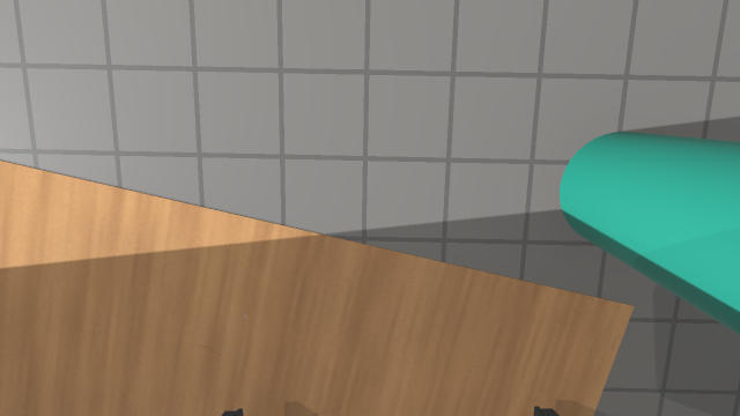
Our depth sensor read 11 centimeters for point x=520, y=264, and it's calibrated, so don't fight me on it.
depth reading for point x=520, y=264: 11 centimeters.
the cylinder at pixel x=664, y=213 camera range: 7 centimeters.
